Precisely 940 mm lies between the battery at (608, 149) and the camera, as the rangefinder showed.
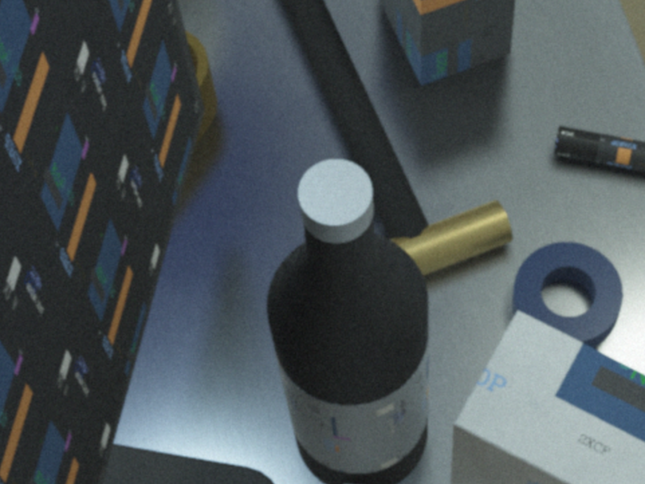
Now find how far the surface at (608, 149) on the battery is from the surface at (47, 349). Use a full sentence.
A string stretched from the surface at (608, 149) on the battery to the surface at (47, 349) would measure 407 mm.

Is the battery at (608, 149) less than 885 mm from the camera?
nope

